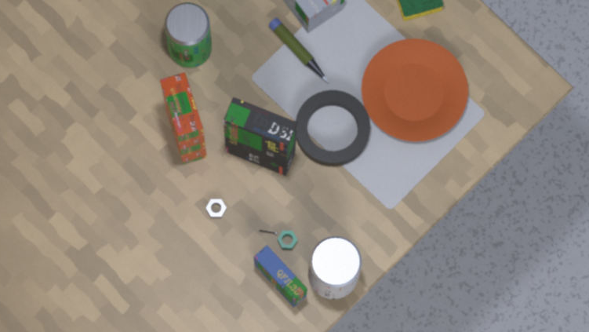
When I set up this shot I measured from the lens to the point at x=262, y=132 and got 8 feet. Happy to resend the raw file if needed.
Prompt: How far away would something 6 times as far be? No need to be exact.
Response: 48 feet

